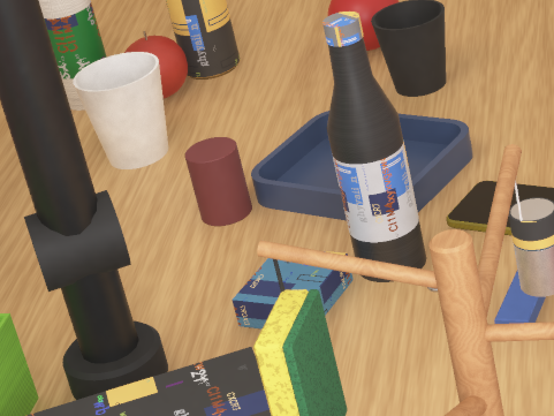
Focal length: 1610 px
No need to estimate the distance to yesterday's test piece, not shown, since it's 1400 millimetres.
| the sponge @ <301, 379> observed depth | 938 millimetres |
